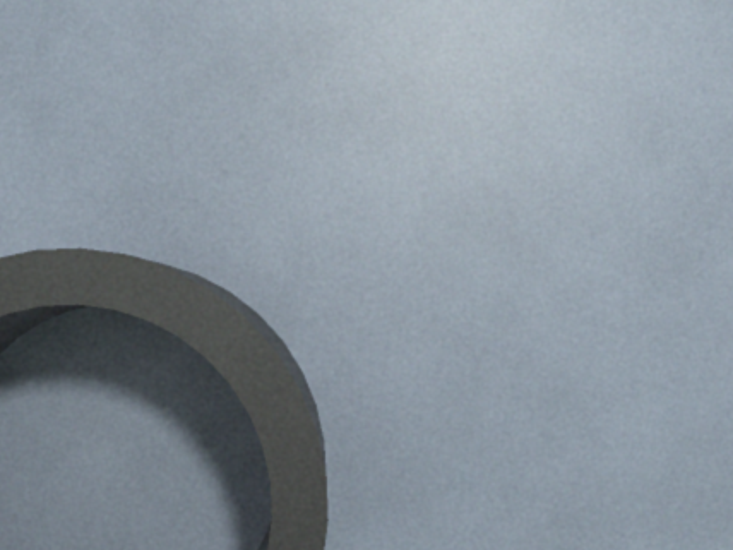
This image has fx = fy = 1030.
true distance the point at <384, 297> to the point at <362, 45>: 59 millimeters
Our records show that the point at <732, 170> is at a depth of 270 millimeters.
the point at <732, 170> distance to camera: 270 millimeters
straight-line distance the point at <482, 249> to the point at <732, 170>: 67 millimeters
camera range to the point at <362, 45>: 266 millimeters
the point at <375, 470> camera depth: 263 millimeters
